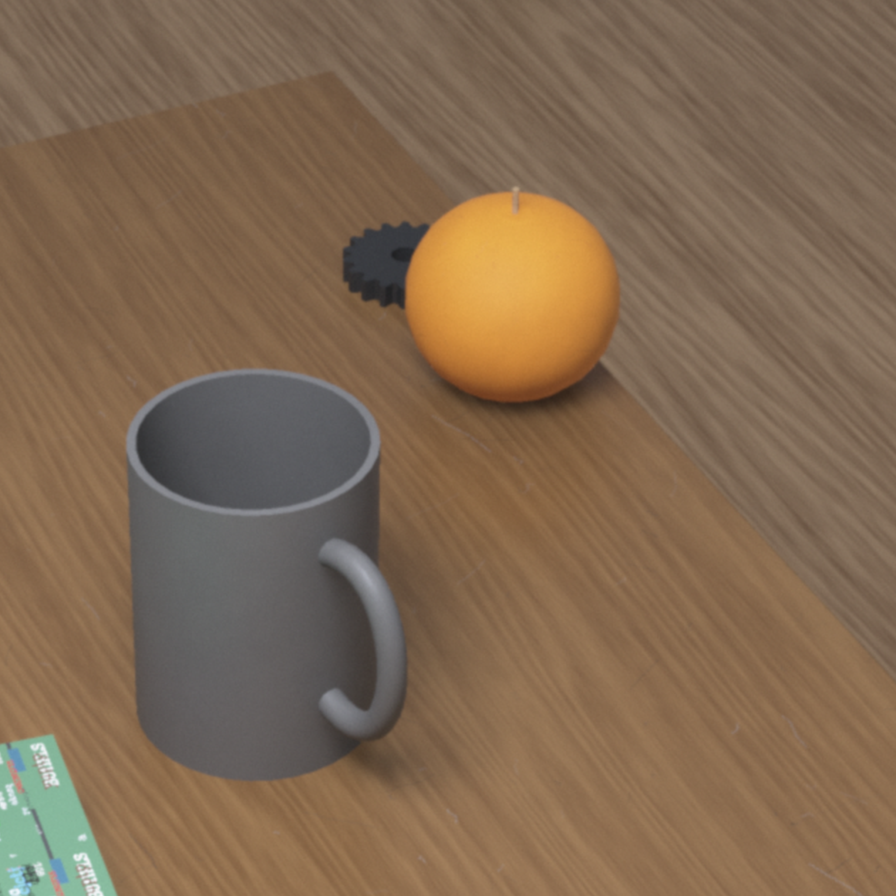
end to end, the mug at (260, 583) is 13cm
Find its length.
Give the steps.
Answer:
Actual size ≈ 13.0 cm (given)
So the length is 13.0 cm.
